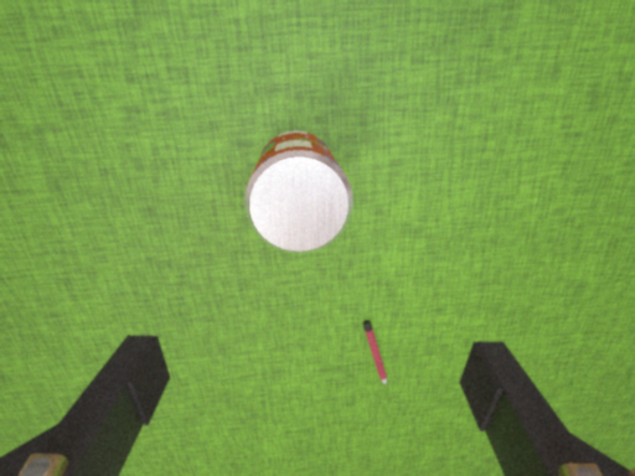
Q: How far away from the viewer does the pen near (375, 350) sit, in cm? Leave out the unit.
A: 41.3
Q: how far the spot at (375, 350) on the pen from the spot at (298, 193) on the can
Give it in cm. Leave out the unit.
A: 27.4
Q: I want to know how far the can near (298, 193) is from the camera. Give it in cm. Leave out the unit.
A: 21.6
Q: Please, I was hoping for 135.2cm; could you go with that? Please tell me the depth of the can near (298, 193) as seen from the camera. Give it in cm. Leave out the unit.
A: 21.6
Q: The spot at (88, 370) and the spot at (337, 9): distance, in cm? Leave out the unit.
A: 48.1
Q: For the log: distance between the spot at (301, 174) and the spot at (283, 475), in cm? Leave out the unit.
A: 52.8
